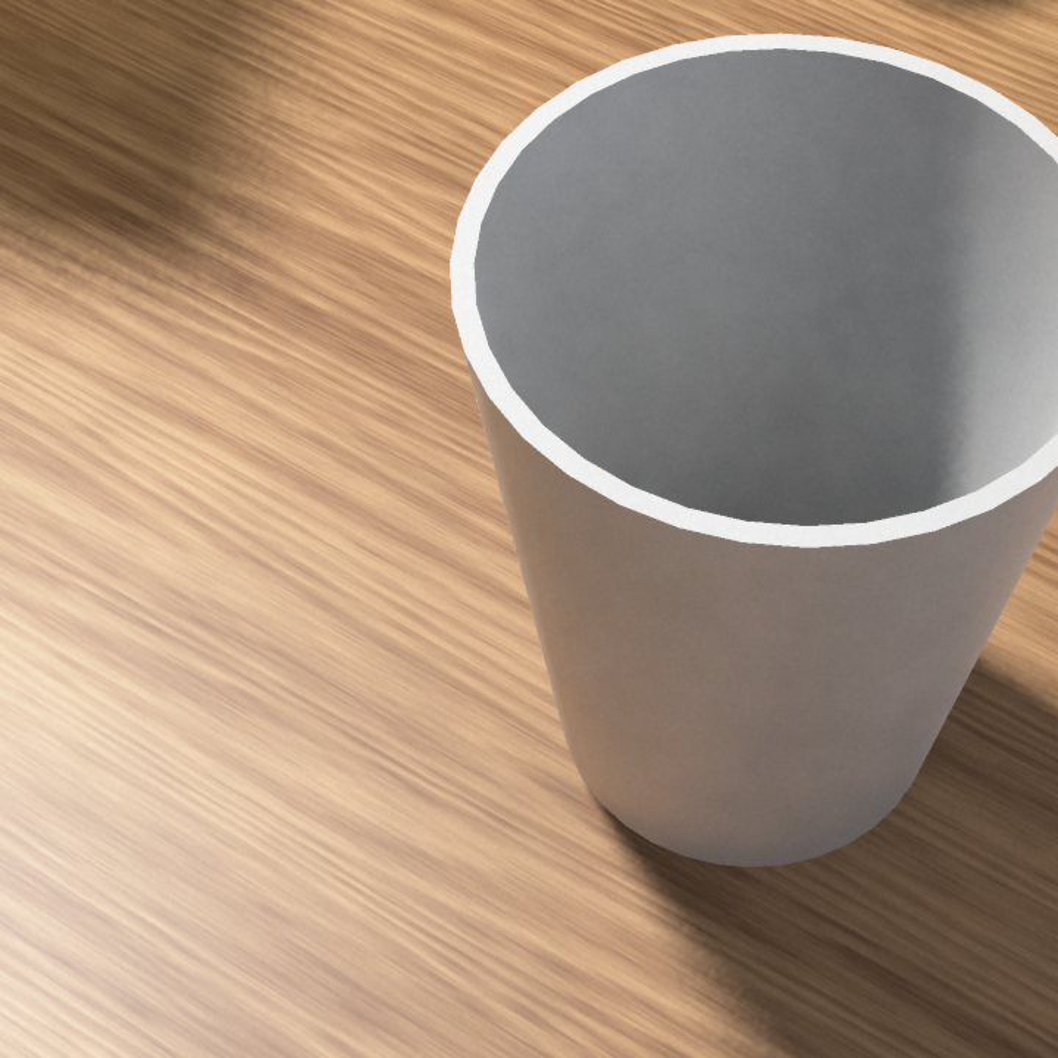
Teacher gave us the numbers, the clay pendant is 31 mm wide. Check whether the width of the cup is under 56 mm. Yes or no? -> no
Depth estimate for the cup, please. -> 350 mm
